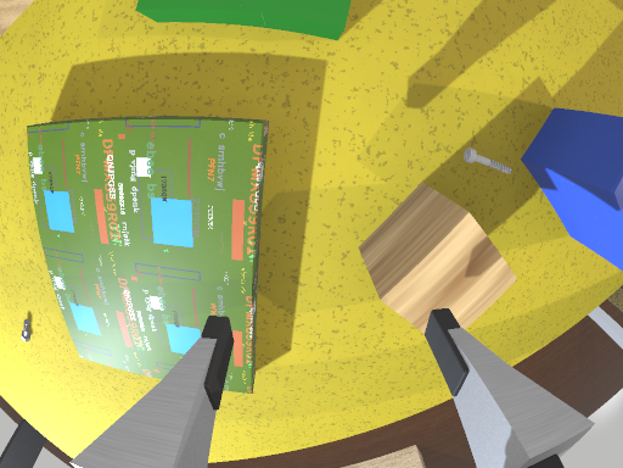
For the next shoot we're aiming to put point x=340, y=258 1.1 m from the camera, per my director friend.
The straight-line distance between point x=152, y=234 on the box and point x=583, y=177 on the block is 0.199 m.
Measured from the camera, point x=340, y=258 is 0.157 m away.
